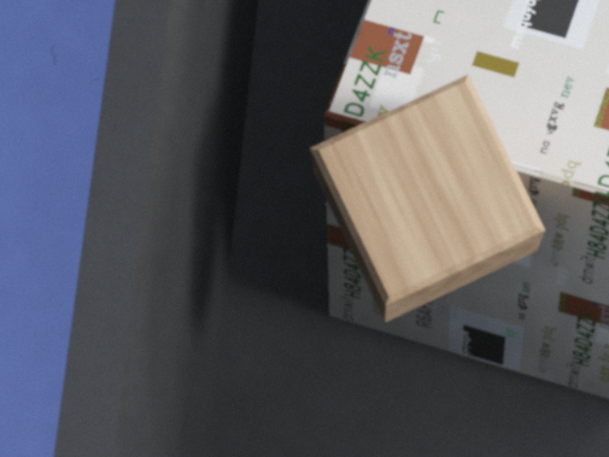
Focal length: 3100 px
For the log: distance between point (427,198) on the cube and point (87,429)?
10.3 cm
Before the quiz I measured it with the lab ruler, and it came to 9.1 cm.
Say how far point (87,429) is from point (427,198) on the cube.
9.1 cm
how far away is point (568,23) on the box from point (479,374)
8.7 cm
